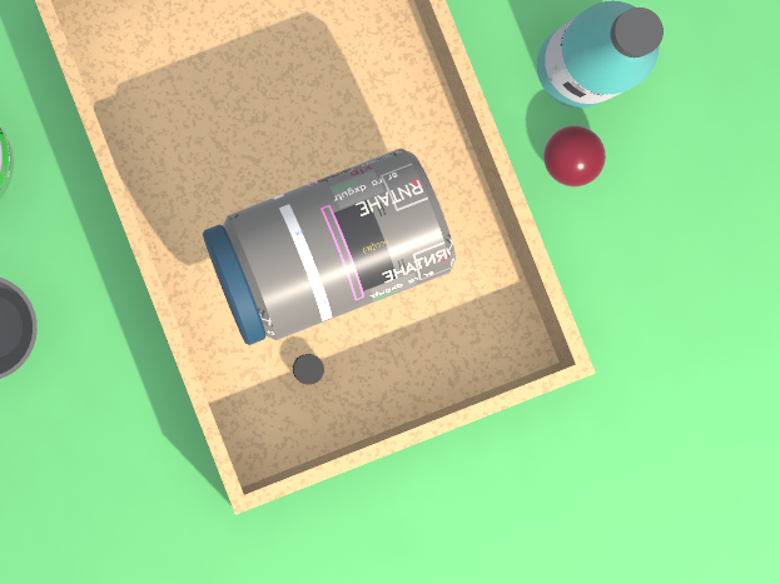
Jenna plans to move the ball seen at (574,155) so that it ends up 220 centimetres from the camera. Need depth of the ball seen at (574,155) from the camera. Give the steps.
Actual size ≈ 4.1 cm
Opposite edges: (552, 134), (595, 176)
Size in pixels = √((595 - 552)² + (176 - 134)²) = 60 px
Focal length ≈ 2650 px
Distance = focal length · actual size / size in pixels = 2650 · 4.1 / 60 = 181.1 cm
